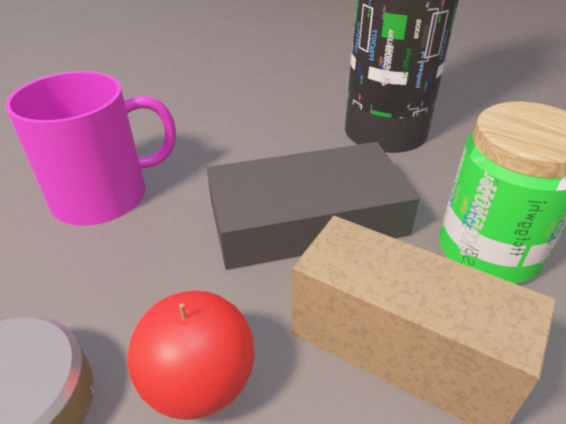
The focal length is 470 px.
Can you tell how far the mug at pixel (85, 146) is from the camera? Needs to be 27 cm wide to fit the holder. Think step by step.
Physical size ≈ 11.4 cm
Edges: (32, 168), (167, 109)
Size in pixels = √((167 - 32)² + (168 - 109)²) = 147 px
Depth = focal length · physical size / size in pixels = 470 · 11.4 / 147 = 36.4 cm
